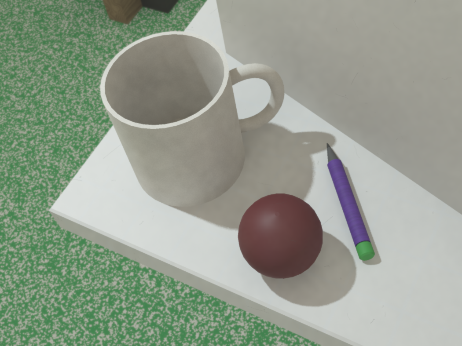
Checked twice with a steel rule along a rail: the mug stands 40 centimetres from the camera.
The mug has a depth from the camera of 40 centimetres.
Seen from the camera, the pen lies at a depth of 36 centimetres.
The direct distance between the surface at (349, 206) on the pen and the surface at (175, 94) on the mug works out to 13 centimetres.
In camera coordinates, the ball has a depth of 32 centimetres.
